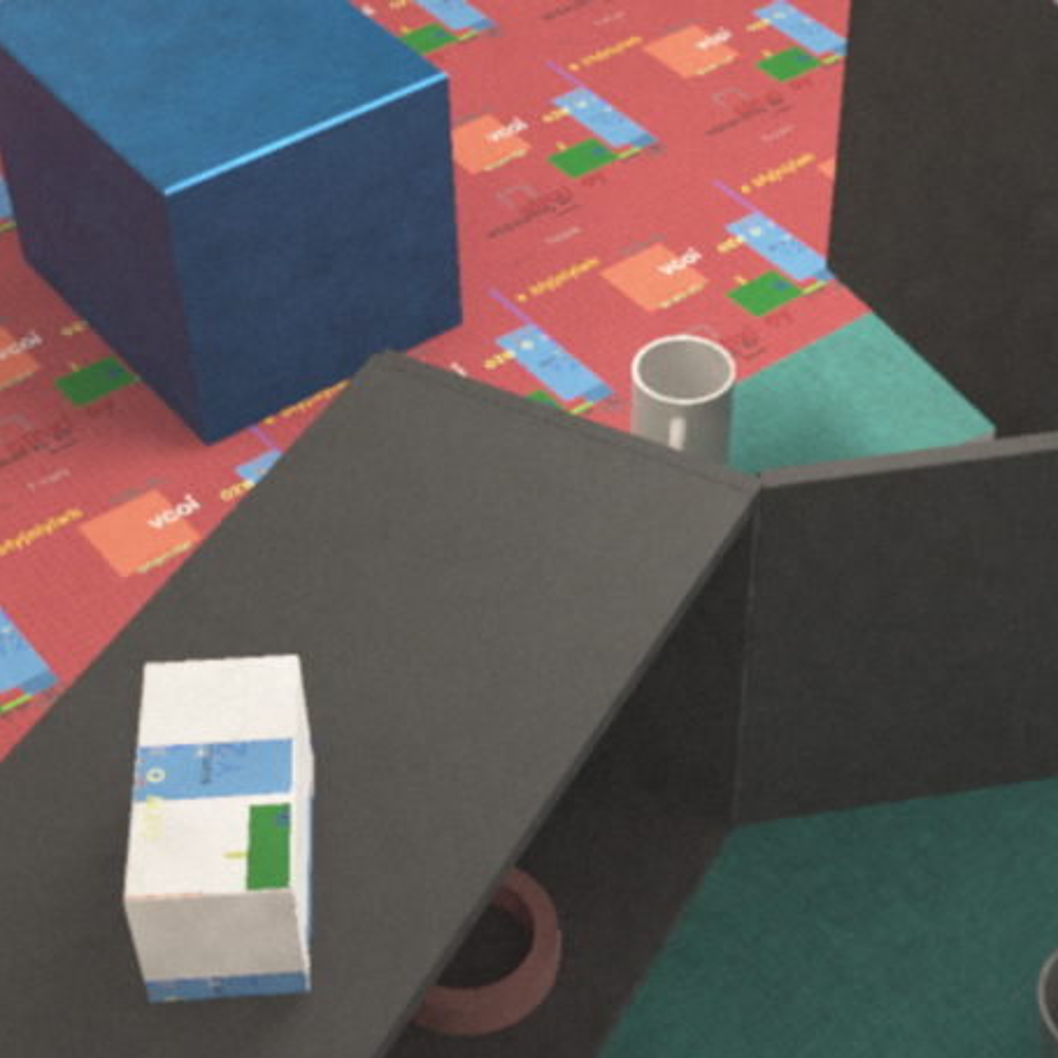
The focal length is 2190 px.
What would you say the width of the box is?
2.9 inches
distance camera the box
34.1 inches
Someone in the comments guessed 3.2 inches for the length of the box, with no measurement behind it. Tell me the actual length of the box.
5.5 inches
